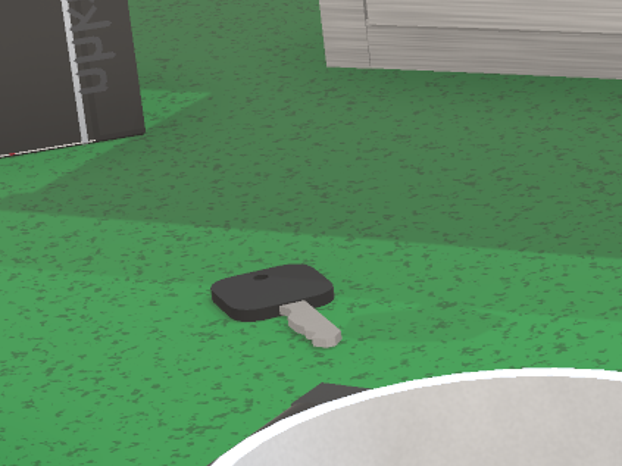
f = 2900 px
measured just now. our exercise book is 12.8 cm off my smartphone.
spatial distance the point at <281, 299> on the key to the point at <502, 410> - 30.3 cm
